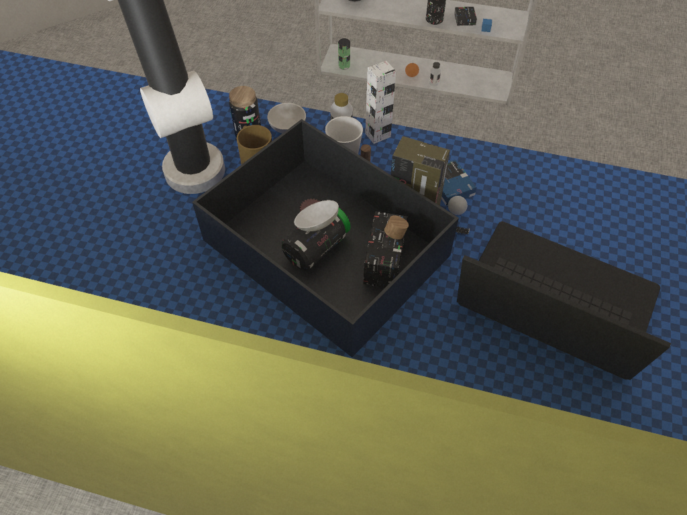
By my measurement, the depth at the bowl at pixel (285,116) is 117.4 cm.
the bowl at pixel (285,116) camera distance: 117.4 cm
